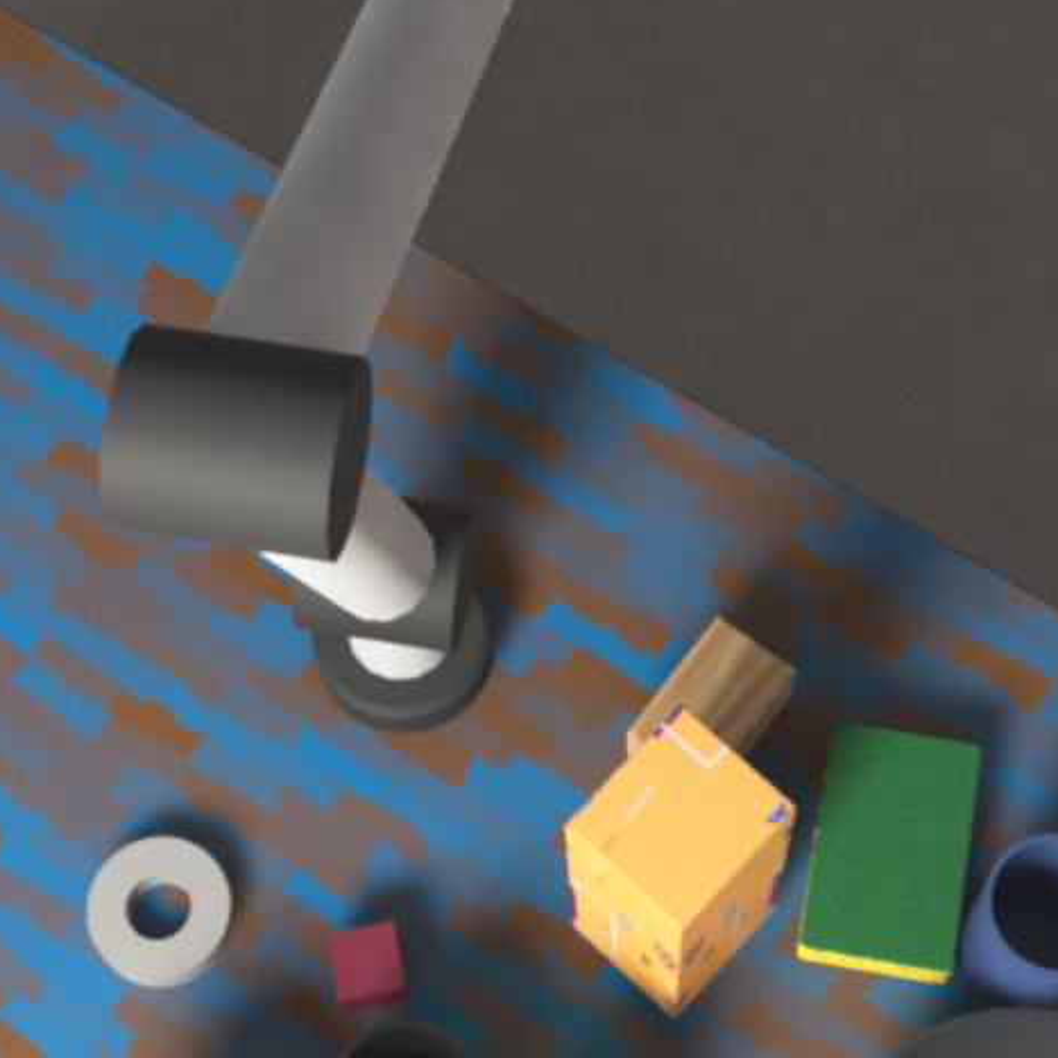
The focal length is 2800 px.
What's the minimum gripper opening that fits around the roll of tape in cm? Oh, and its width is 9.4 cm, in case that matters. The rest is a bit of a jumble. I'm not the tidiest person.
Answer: 9.4 cm
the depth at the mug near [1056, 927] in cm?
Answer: 187.3 cm
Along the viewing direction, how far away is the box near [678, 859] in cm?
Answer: 161.8 cm
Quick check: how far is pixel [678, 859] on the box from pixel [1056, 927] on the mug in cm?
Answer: 37.6 cm
